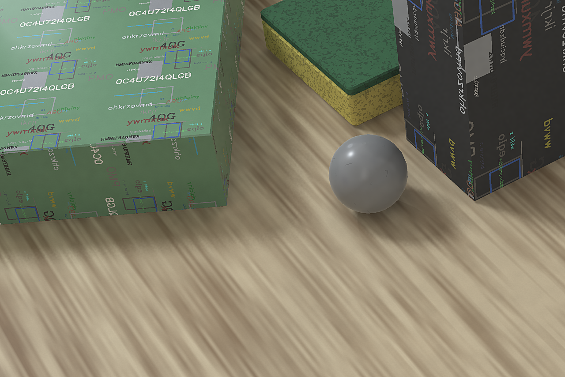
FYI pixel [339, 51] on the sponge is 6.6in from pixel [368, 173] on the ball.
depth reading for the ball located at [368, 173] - 41.5in.
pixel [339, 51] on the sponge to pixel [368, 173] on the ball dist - 6.6in.
